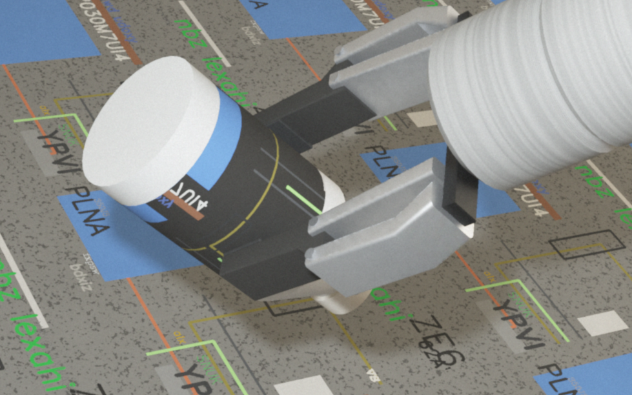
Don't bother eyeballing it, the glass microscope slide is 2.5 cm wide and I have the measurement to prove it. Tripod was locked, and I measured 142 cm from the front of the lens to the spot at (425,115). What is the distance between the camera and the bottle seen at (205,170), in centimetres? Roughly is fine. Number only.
77
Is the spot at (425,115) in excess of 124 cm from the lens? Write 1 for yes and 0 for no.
1
